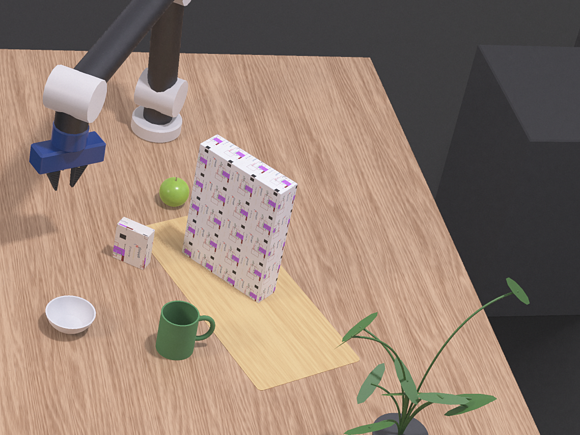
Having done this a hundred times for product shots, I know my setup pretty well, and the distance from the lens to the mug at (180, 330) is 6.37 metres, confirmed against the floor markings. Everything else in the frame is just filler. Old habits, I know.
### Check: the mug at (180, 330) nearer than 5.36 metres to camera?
Nope.

